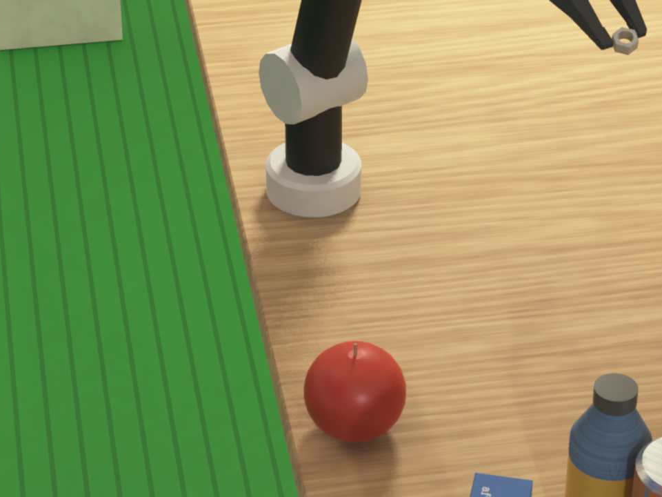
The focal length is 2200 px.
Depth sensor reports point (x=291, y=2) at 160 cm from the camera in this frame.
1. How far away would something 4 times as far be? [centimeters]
640 cm.
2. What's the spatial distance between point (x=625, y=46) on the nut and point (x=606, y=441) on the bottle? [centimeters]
19 cm.
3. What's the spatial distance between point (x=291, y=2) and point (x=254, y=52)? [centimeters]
7 cm.
